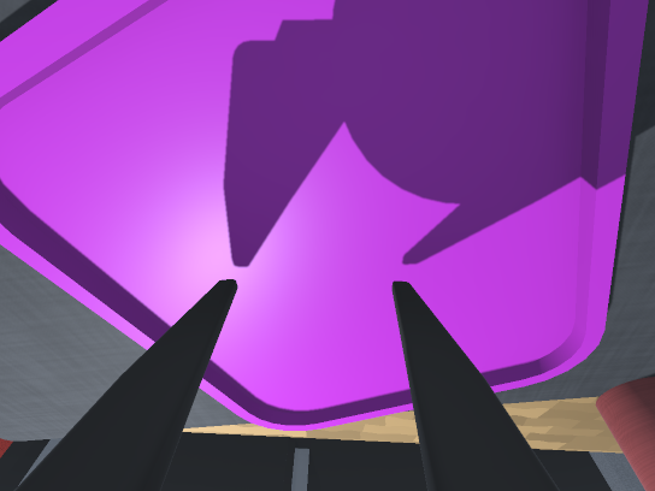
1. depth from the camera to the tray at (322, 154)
9 cm.
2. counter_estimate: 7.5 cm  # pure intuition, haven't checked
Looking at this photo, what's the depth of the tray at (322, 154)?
9 cm.
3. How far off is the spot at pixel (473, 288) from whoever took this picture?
12.4 cm.
